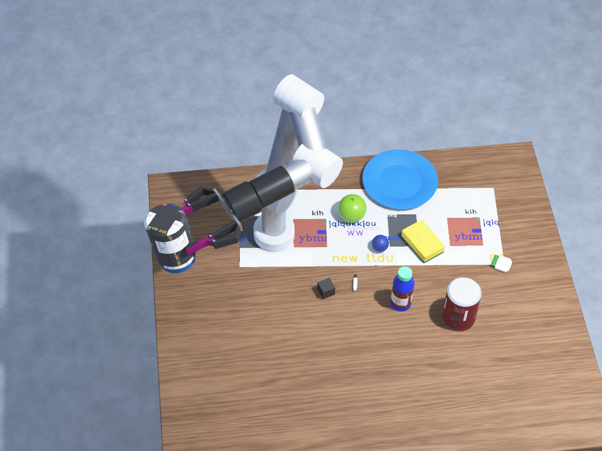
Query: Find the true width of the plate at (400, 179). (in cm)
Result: About 18 centimeters
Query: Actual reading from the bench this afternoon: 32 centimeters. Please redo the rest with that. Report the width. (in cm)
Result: 32 centimeters
